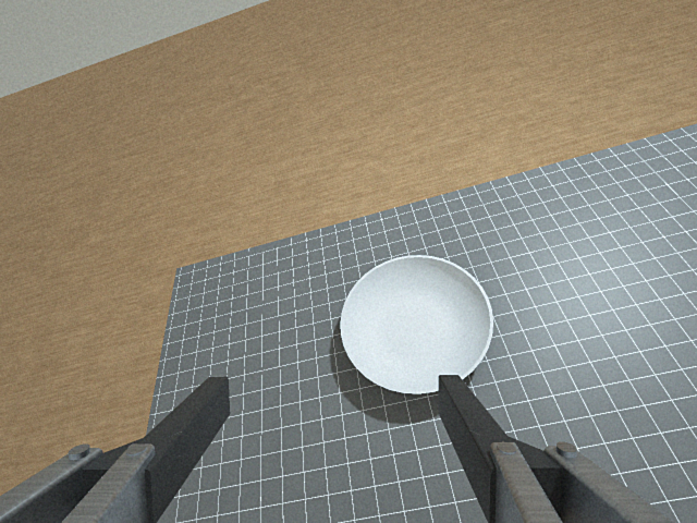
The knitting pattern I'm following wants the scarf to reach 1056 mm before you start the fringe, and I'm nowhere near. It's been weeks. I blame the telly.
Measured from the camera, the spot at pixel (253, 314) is 508 mm away.
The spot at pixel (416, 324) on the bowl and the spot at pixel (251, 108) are 2542 mm apart.
